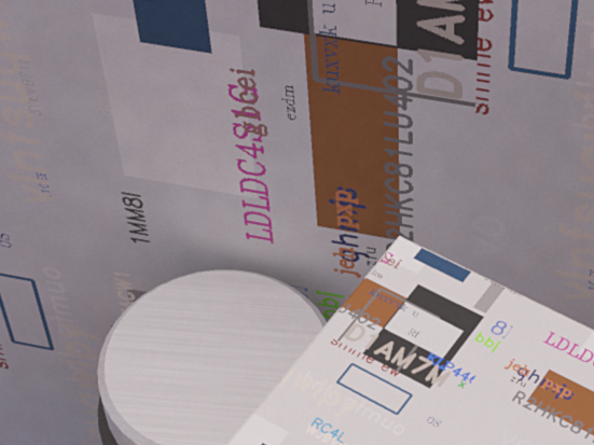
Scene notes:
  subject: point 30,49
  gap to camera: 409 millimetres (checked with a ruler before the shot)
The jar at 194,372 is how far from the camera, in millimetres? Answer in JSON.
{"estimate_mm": 425}

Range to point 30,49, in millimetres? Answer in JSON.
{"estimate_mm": 409}

